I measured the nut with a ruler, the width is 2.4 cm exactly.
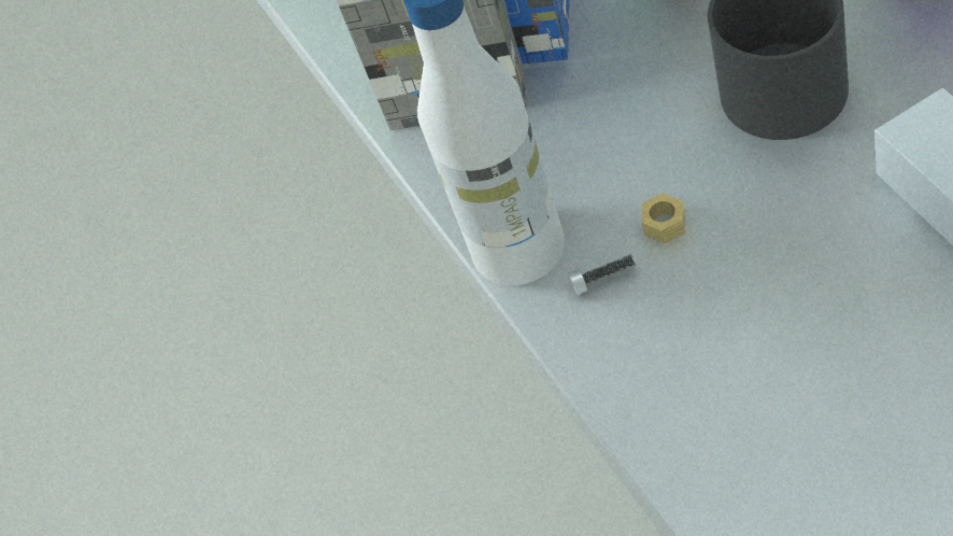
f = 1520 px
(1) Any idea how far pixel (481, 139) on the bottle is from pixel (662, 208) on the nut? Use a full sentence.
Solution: The direct distance between pixel (481, 139) on the bottle and pixel (662, 208) on the nut works out to 14.6 cm.
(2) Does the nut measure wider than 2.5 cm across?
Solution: No
